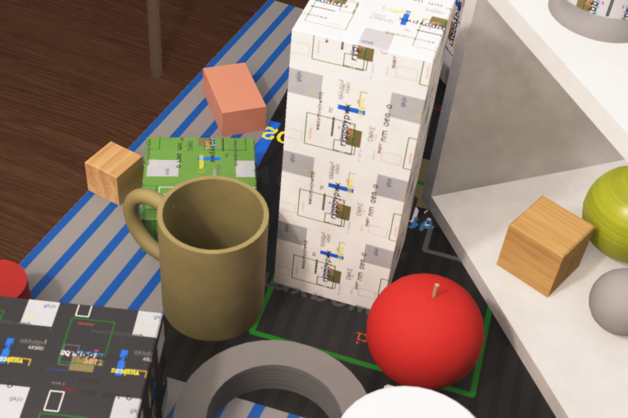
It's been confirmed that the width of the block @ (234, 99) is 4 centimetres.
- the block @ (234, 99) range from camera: 71 centimetres.
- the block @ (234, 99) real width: 4 centimetres.
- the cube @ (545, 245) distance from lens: 58 centimetres.
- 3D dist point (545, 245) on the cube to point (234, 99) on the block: 27 centimetres.
